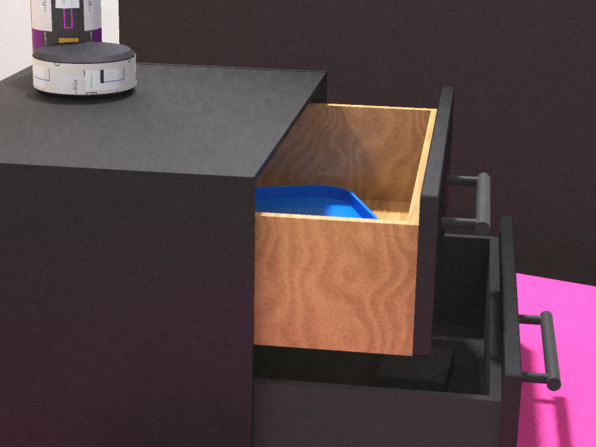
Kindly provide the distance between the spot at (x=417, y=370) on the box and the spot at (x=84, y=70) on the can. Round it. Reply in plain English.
About 37 cm, straight-line.

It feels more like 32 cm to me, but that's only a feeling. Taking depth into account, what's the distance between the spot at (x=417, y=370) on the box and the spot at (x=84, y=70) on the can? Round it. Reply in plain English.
Just about 37 cm.

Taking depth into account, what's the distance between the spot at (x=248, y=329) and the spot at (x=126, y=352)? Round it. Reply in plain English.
Approximately 9 cm.

